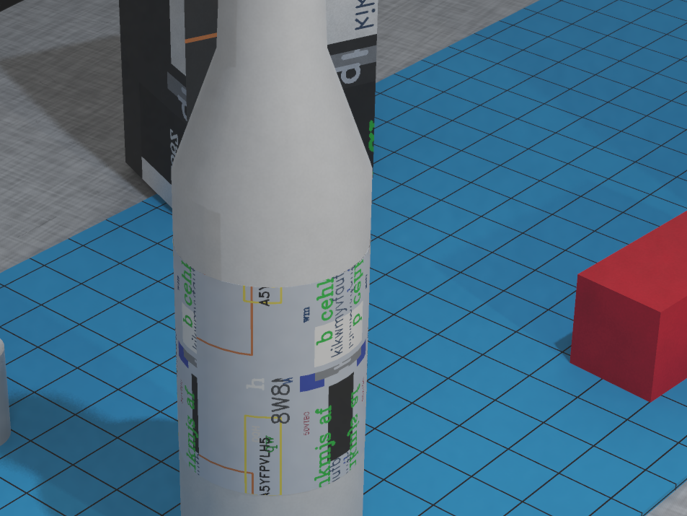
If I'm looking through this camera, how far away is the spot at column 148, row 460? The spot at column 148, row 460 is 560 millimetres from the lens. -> 560 millimetres.
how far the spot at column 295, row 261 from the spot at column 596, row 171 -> 272 millimetres.
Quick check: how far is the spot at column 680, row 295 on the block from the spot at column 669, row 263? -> 18 millimetres.
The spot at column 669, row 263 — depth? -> 597 millimetres.
